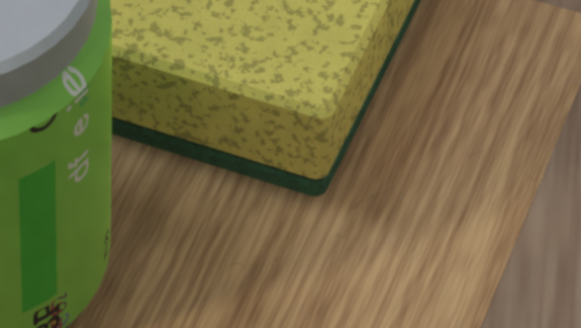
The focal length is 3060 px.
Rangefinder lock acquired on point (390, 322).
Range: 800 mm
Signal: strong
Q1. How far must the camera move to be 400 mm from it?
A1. 400 mm

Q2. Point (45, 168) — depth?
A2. approx. 734 mm

